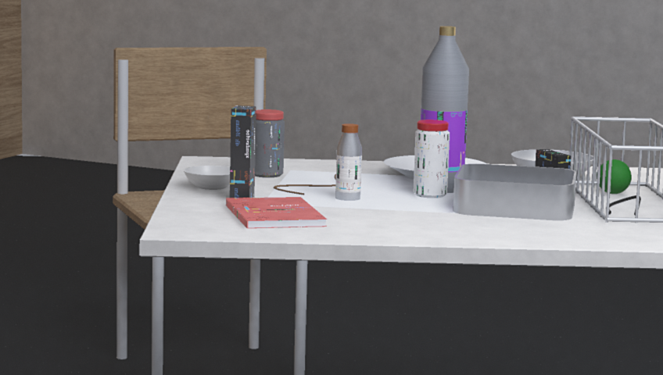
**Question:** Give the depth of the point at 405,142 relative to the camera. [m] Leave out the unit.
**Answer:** 6.77

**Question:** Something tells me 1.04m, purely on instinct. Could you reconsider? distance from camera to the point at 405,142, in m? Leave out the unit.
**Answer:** 6.77

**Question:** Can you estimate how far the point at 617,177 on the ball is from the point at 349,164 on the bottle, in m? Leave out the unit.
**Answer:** 0.52

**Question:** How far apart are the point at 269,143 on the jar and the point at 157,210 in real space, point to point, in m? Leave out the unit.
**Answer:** 0.4

